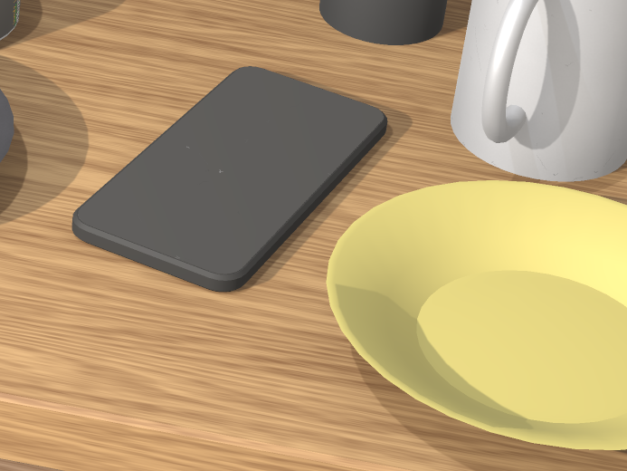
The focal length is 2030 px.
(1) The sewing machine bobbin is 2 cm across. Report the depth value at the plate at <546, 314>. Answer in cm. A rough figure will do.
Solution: 78
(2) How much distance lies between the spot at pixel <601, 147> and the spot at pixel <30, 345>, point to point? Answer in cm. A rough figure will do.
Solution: 27
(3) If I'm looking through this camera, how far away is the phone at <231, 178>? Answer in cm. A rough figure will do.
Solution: 82
